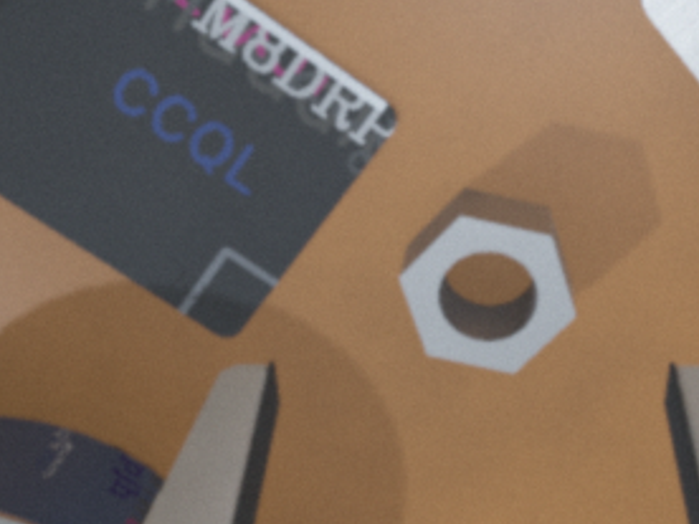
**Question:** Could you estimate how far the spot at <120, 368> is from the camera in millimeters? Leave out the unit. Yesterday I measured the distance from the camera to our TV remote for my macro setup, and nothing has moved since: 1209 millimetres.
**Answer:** 206

